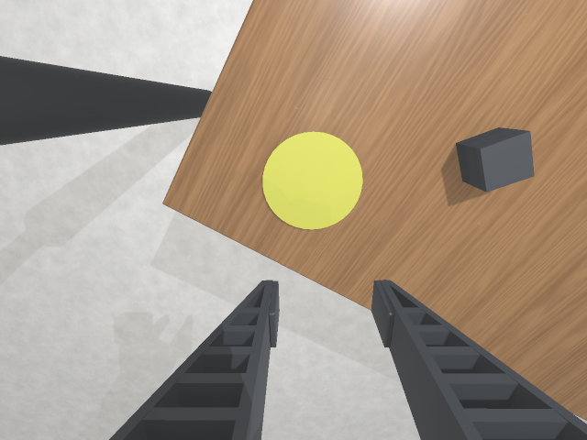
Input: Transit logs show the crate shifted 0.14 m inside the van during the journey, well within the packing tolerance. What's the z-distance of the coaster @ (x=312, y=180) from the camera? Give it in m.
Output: 0.295 m
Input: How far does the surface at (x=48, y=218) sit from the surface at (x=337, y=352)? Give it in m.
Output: 1.469 m
